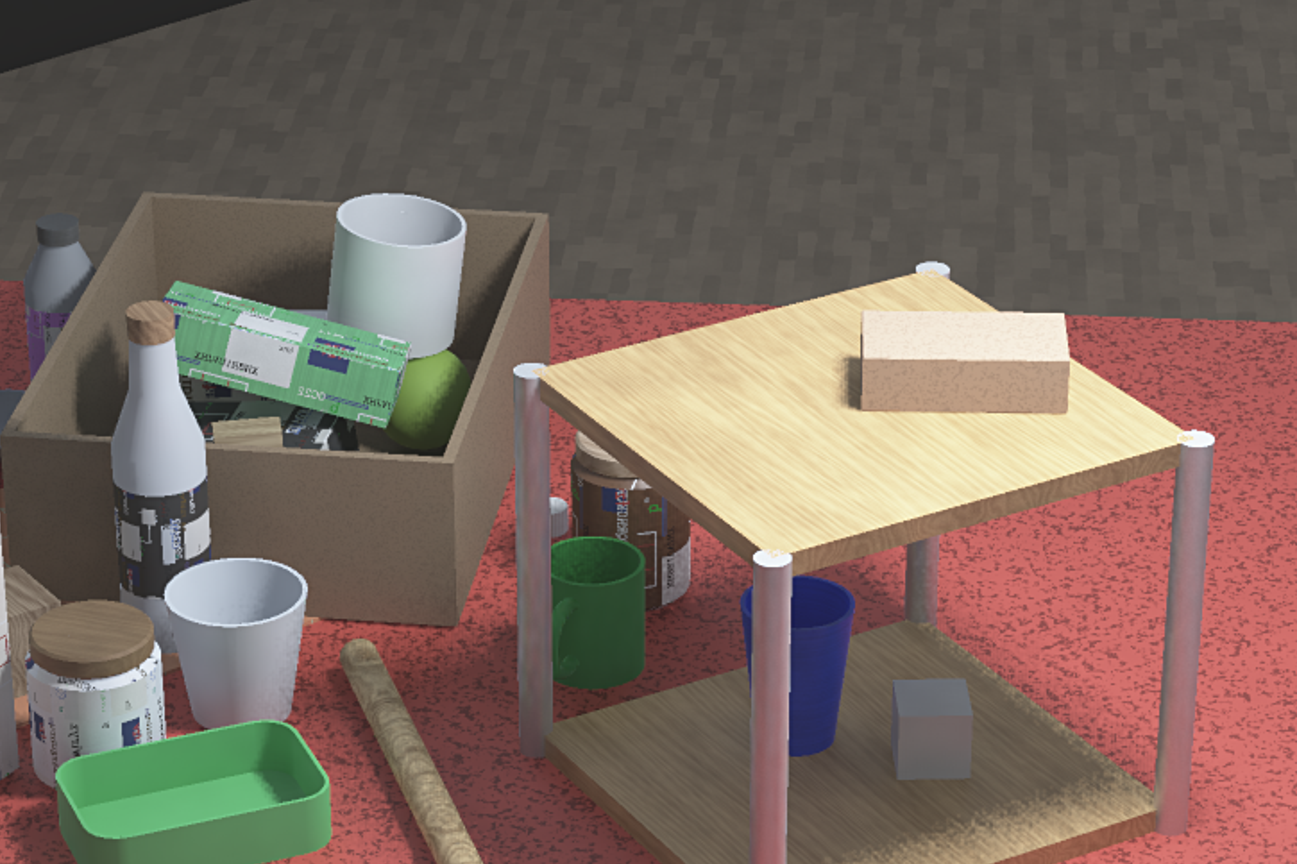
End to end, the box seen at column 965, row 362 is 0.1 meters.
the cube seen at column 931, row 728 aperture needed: 0.04 meters
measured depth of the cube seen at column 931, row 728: 2.19 meters
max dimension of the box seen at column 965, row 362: 0.1 meters
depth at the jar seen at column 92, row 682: 2.18 meters
